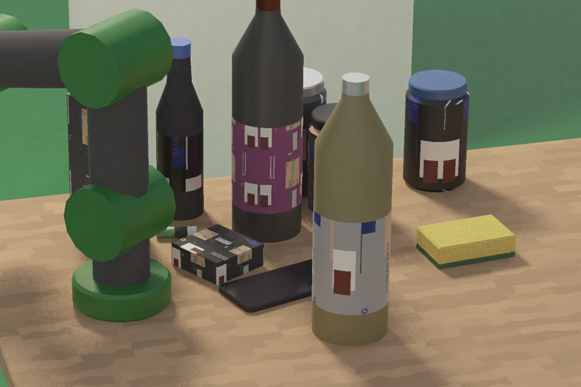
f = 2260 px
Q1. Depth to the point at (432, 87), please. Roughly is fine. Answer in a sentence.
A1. The camera is 2.9 metres from the point at (432, 87).

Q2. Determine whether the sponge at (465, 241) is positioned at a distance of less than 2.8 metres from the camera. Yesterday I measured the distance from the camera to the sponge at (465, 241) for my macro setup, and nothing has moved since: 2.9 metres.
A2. No

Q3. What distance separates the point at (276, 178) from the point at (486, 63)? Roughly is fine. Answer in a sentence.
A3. It comes to 2.6 metres.

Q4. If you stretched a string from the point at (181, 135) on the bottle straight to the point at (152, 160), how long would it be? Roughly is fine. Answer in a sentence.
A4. I get 1.8 metres.

